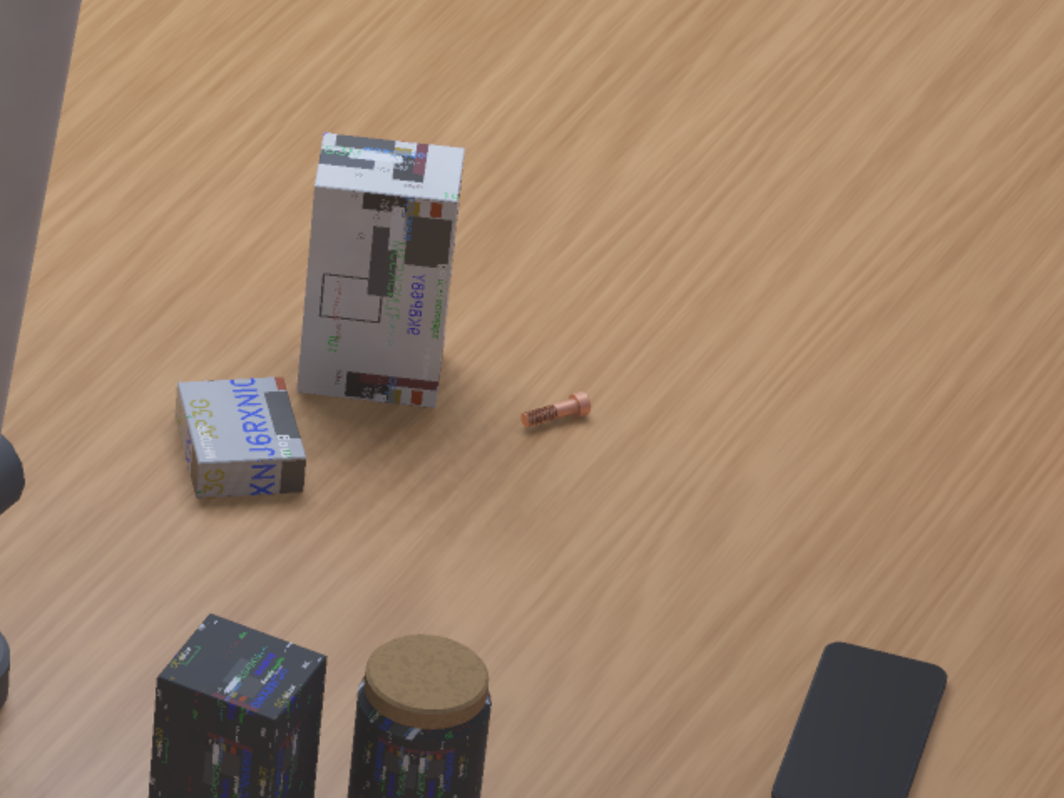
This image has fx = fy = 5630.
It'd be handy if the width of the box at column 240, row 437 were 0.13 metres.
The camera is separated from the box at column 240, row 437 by 3.55 metres.
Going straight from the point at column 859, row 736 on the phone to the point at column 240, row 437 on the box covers 0.44 metres.
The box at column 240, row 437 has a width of 0.07 metres.
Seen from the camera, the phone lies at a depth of 3.38 metres.
